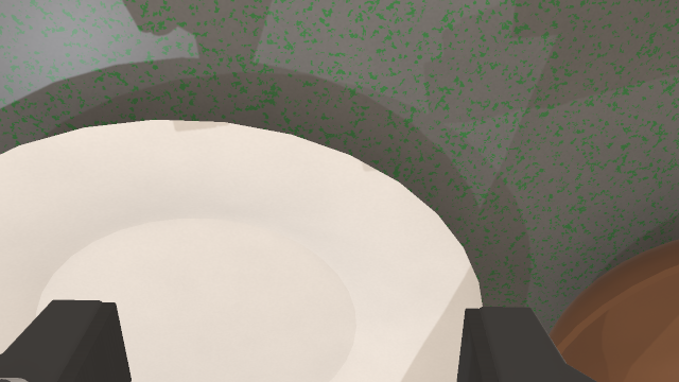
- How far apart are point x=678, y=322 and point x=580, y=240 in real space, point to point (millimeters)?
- Between point x=678, y=322 and point x=580, y=240, the distance is 57 mm.
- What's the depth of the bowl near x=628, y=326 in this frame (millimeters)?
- The depth at the bowl near x=628, y=326 is 216 mm.
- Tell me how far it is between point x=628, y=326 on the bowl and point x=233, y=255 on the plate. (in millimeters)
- Measured in 3D, the distance from point x=628, y=326 on the bowl to point x=233, y=255 on the plate is 137 mm.
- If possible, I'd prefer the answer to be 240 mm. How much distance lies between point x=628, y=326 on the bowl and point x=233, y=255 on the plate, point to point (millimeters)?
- The direct distance between point x=628, y=326 on the bowl and point x=233, y=255 on the plate works out to 137 mm.
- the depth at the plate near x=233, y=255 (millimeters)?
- The distance from the camera to the plate near x=233, y=255 is 177 mm.
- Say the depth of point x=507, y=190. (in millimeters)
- The camera sees point x=507, y=190 at a depth of 179 mm.
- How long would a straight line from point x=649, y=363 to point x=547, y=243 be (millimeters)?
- The direct distance between point x=649, y=363 and point x=547, y=243 works out to 77 mm.
